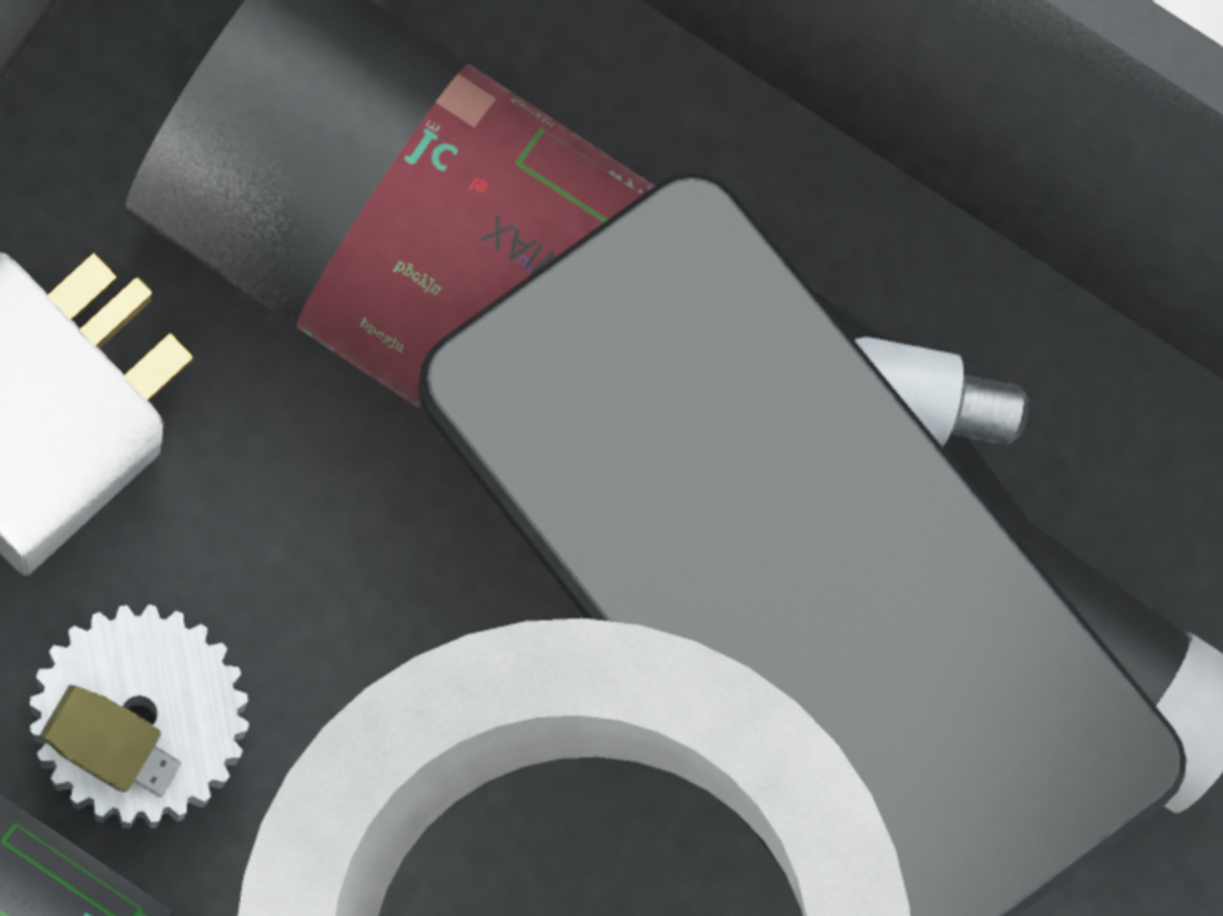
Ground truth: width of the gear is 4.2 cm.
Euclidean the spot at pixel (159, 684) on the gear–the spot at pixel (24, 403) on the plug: 6.7 cm.
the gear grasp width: 4.2 cm.
